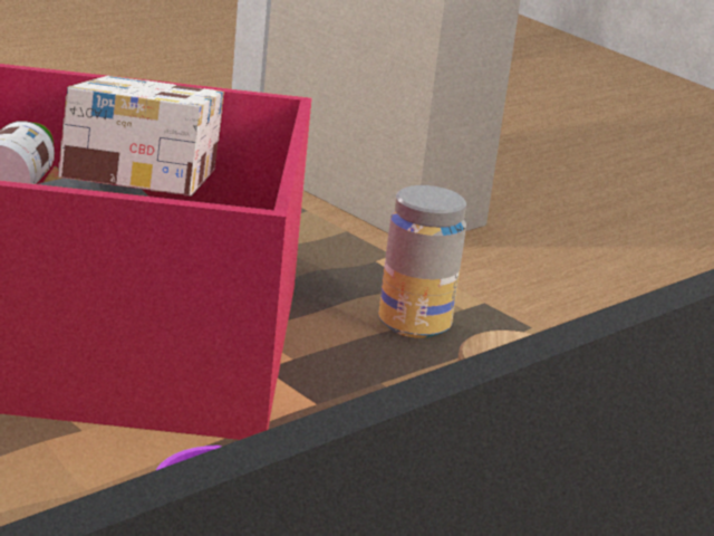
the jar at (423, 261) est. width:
60 millimeters.
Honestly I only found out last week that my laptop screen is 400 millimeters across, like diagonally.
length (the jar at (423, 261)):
123 millimeters.
